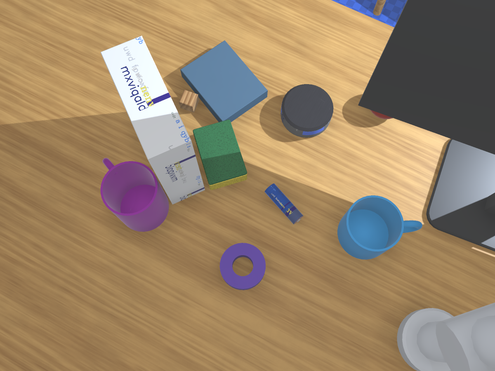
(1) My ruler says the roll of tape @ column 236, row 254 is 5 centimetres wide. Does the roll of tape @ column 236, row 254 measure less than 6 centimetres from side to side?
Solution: yep
